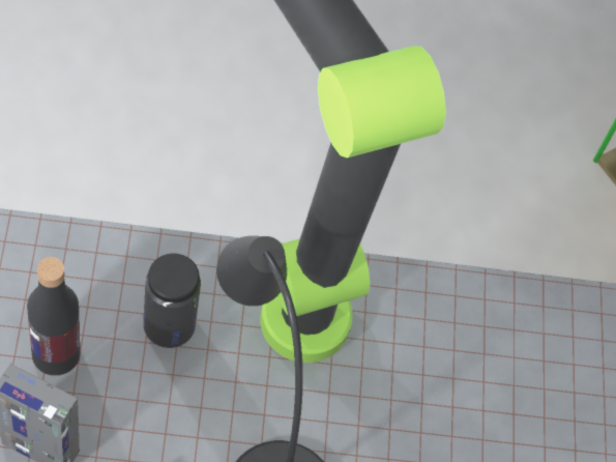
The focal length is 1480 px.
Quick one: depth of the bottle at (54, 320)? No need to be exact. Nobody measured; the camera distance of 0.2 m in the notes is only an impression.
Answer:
approximately 1.7 m
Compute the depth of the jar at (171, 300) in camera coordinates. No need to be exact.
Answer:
approximately 1.8 m
